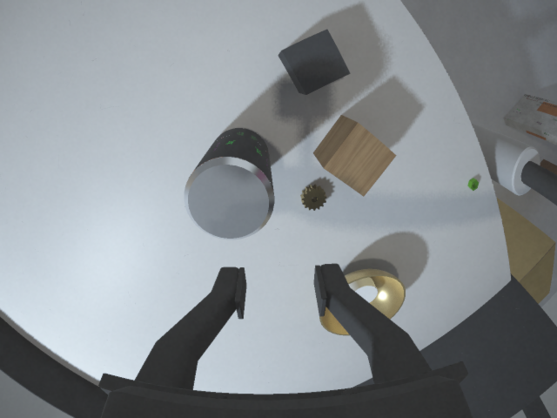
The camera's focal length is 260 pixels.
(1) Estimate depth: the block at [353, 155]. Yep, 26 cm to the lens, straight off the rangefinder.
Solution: 26 cm.
